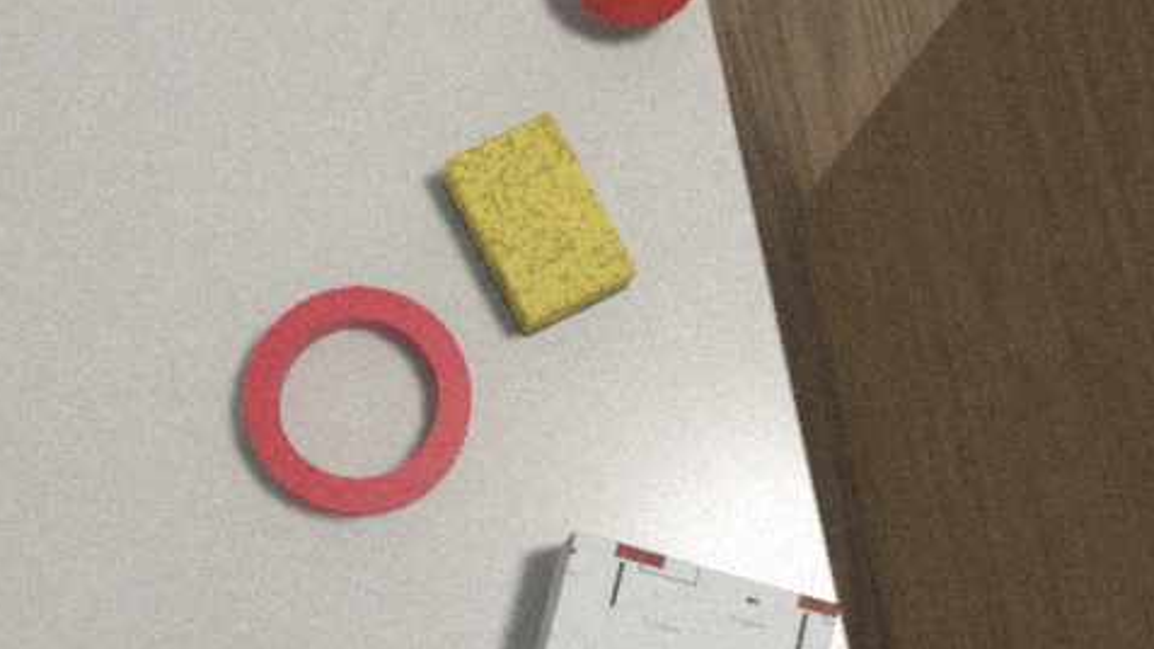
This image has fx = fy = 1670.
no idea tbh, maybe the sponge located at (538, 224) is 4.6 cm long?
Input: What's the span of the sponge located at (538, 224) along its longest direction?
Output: 9.3 cm.
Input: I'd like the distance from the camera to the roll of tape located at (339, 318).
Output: 78.8 cm.
